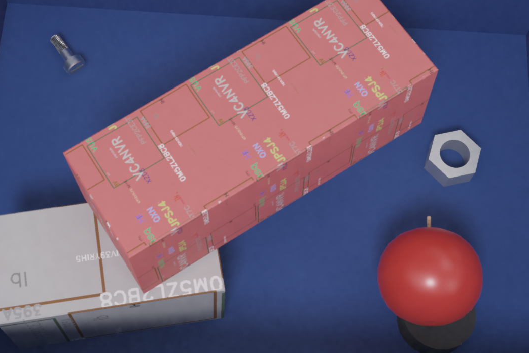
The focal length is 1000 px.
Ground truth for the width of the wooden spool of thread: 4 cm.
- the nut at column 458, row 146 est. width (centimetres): 3
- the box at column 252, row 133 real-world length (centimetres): 20
